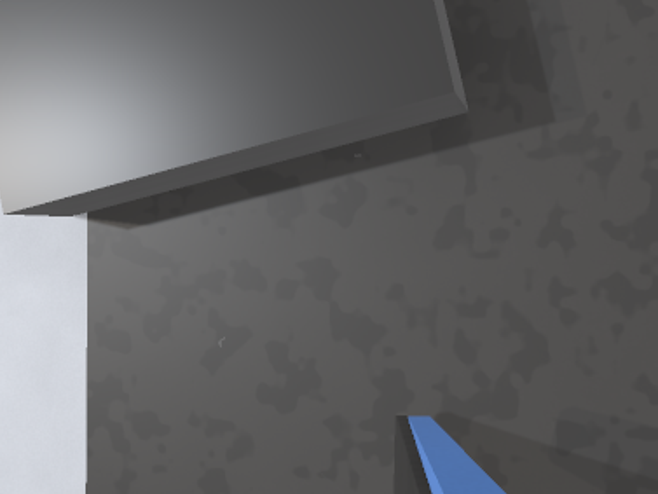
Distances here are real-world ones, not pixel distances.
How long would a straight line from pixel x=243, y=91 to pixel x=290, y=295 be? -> 0.061 meters
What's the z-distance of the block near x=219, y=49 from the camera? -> 0.205 meters
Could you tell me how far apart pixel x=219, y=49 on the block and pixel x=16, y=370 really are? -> 0.124 meters
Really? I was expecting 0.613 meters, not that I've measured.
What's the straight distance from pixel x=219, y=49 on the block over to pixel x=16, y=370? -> 0.124 meters
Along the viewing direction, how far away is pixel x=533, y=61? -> 0.218 meters
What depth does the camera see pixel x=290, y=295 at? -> 0.236 meters
